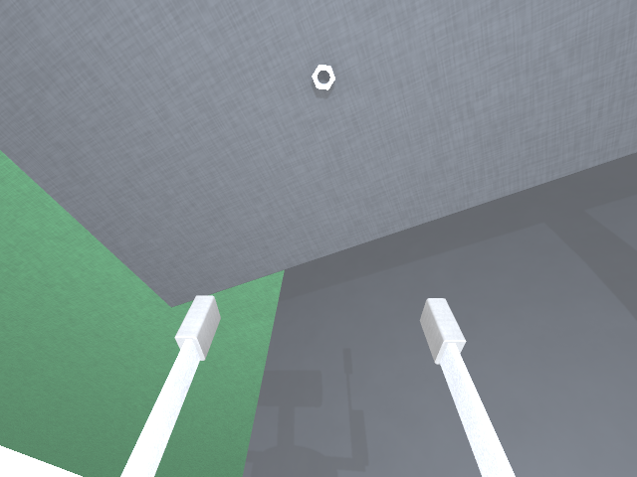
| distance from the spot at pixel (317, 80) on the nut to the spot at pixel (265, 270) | 10.3 inches |
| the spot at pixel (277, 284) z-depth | 56.6 inches |
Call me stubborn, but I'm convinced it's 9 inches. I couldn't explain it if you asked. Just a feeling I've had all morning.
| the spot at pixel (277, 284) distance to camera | 56.6 inches |
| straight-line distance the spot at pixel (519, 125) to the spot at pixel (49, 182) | 21.5 inches |
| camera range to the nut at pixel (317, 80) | 10.3 inches |
